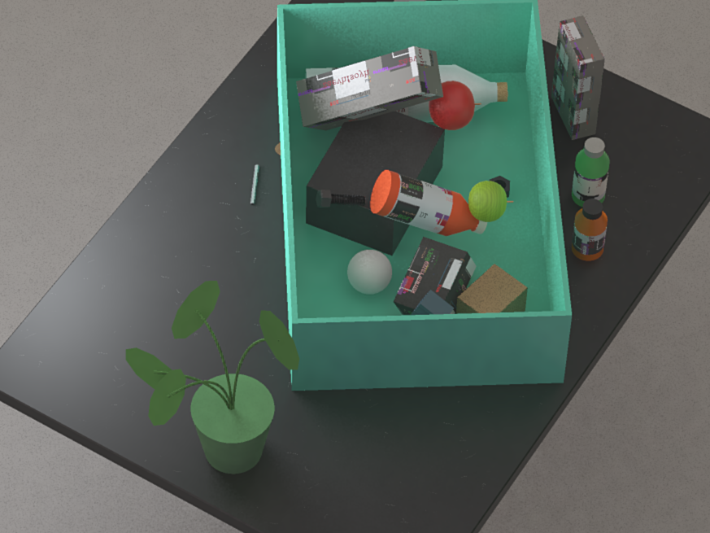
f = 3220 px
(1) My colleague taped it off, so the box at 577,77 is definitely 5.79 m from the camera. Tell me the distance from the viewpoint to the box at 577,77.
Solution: 5.79 m
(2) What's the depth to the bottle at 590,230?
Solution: 5.69 m
